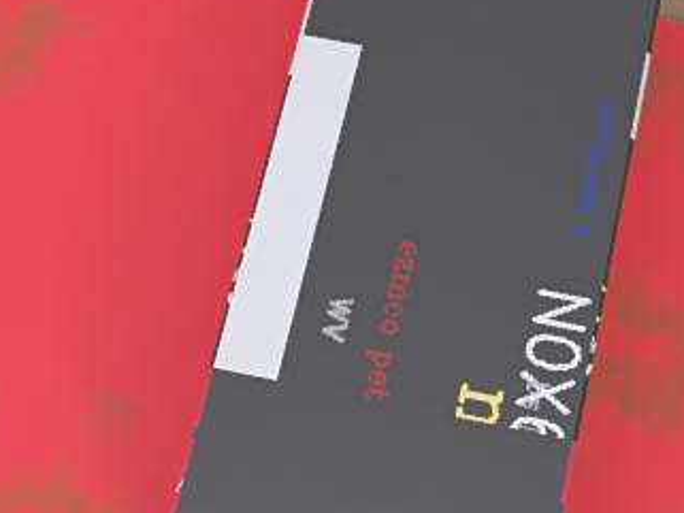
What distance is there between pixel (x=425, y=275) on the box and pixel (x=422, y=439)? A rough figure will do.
3 centimeters.
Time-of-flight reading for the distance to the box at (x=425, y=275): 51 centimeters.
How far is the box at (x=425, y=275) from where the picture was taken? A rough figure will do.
51 centimeters.
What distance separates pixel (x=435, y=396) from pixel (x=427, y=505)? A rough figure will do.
2 centimeters.
